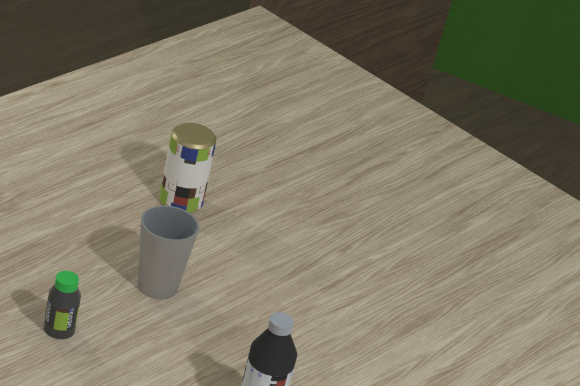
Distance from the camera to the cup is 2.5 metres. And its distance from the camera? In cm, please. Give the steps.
Depth ≈ 250.0 cm, as given
So the depth is 250.0 cm.
